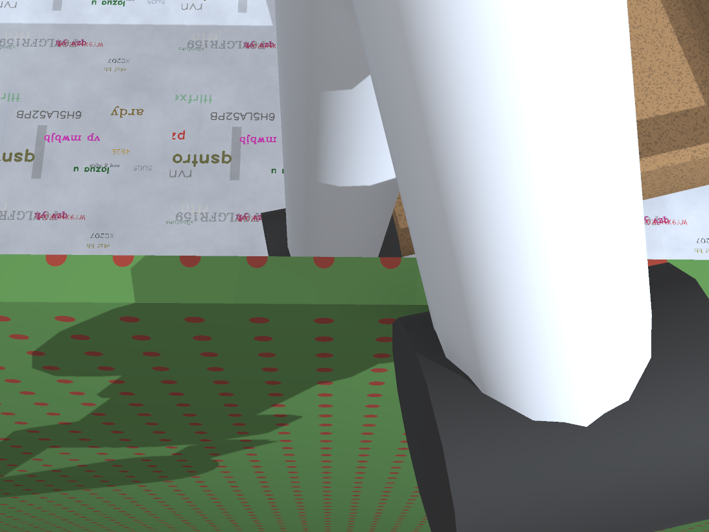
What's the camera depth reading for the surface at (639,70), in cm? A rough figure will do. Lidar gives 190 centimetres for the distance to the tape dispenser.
103 centimetres or so.

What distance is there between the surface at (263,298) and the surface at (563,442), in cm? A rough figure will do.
Close to 14 centimetres.

